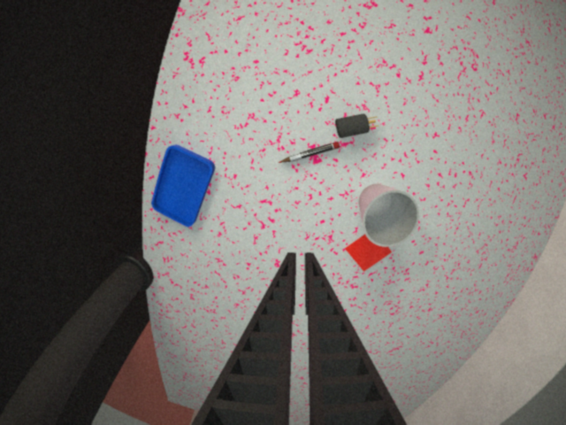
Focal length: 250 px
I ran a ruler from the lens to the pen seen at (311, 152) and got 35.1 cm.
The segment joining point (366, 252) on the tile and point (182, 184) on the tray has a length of 33 cm.
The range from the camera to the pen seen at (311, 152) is 35.1 cm.
